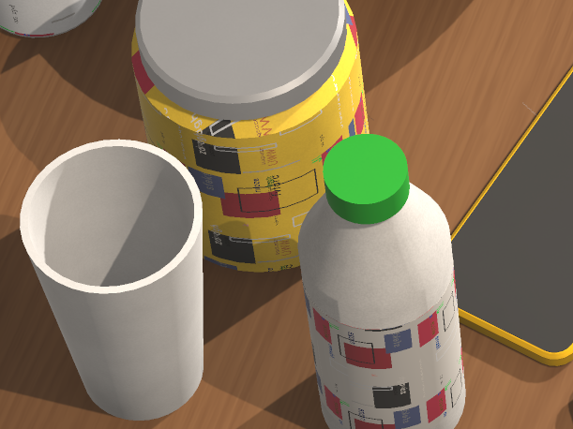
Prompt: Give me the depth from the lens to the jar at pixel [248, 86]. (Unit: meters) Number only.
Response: 1.71

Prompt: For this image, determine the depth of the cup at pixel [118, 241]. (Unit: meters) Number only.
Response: 1.75

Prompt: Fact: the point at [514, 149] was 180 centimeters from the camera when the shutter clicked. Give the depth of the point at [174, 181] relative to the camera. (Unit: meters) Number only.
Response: 1.69

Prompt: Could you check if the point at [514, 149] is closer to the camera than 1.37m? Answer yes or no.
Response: no

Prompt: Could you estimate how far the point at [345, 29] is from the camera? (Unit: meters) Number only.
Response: 1.71

